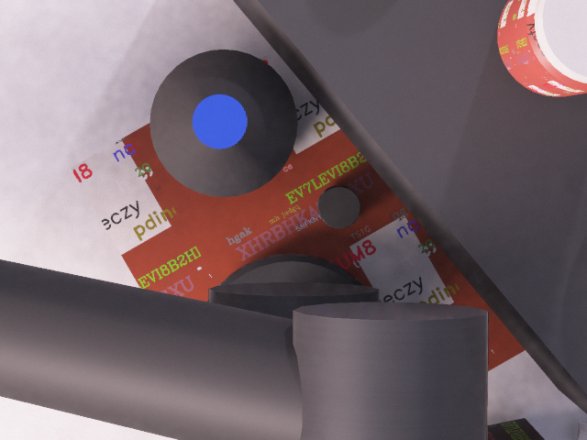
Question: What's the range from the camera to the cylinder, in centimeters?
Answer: 125.6cm.

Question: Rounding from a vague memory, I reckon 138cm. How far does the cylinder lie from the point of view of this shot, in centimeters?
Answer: 125.6cm.

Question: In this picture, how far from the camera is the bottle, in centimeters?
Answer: 97.5cm.

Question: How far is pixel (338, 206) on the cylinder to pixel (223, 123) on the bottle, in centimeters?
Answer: 29.4cm.

